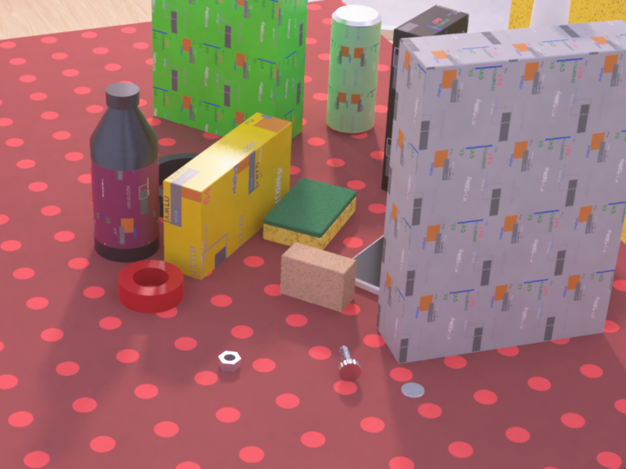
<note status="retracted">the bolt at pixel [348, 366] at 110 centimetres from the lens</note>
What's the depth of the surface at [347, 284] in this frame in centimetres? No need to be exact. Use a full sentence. In camera coordinates, the surface at [347, 284] has a depth of 121 centimetres.
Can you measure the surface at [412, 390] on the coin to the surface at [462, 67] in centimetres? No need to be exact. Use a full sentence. A string stretched from the surface at [412, 390] on the coin to the surface at [462, 67] would measure 27 centimetres.
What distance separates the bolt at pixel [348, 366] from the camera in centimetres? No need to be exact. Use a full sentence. The bolt at pixel [348, 366] is at a depth of 113 centimetres.
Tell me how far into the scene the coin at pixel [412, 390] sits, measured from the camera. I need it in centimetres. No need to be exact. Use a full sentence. The coin at pixel [412, 390] sits 113 centimetres from the camera.
